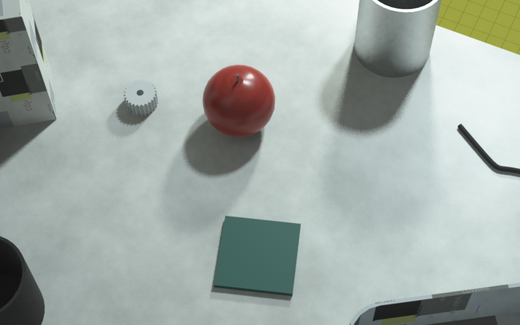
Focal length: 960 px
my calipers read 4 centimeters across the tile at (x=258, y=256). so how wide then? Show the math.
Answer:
True span ≈ 4.0 cm (as stated)
There's nothing to calculate: the width is 4.0 cm.
